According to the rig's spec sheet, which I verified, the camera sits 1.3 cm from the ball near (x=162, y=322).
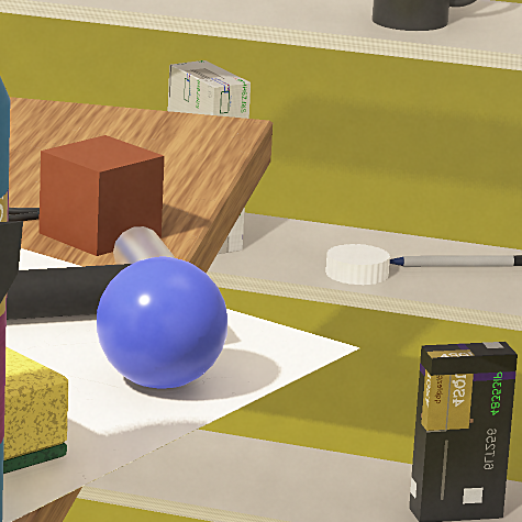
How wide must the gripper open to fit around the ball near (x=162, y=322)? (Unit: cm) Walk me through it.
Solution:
1.3 cm can't be right, so I'll go by the picture.
Distance from the camera ~ 129.9 cm
Opposite edges: (97, 322), (226, 322)
Size in pixels = 226 - 97 = 129 px
Focal length ~ 2760 px
True size = distance from the camera * size in pixels / focal length = 129.9 * 129 / 2760 = 6.1 cm
